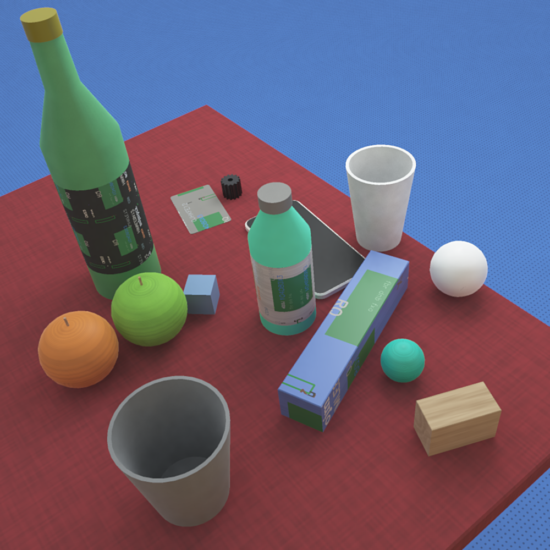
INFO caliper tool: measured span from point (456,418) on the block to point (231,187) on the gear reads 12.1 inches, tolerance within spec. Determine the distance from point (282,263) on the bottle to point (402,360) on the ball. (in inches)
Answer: 4 inches
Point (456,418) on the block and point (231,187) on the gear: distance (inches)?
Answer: 12.1 inches
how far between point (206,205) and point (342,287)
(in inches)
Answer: 6.6 inches
